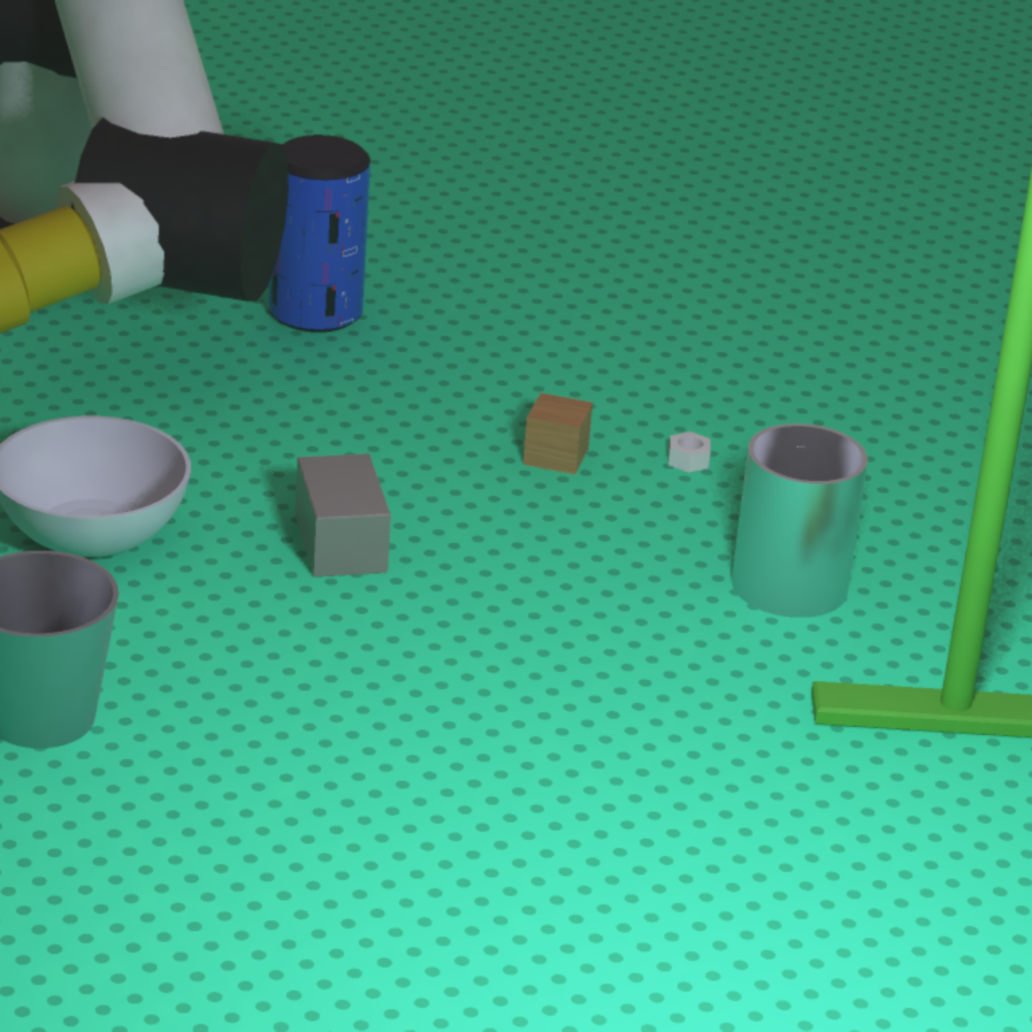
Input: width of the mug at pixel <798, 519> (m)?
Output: 0.07
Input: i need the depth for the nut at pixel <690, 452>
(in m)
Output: 1.99
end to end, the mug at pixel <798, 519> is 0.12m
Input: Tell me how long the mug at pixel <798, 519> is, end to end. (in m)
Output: 0.12
